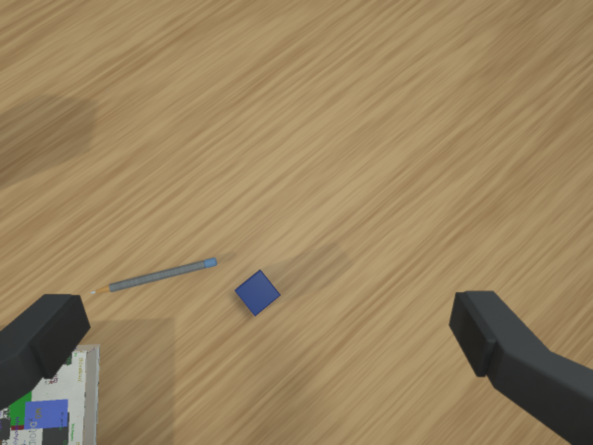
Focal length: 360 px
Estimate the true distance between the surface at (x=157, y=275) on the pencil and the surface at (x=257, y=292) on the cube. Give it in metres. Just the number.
0.083
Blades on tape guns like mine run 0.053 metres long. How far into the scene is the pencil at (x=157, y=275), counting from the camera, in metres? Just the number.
0.294
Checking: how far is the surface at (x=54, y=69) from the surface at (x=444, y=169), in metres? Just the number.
0.358
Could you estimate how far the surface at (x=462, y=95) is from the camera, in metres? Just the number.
0.357
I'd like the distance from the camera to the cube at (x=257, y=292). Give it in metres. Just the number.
0.284
